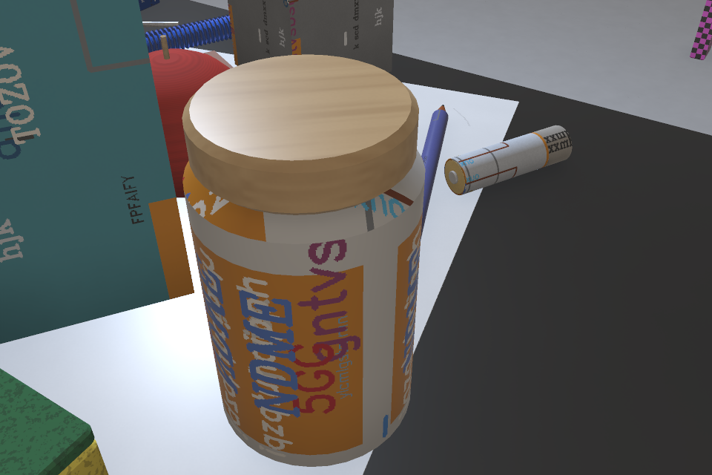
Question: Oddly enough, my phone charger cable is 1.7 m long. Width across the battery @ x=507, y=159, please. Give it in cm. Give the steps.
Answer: Depth ≈ 34.8 cm
Edge pixels: (502, 142), (514, 176)
Size in pixels = √((514 − 502)² + (176 − 142)²) = 36 px
Focal length ≈ 720 px
True size = depth × size in pixels / focal length = 34.8 × 36 / 720 = 1.7 cm
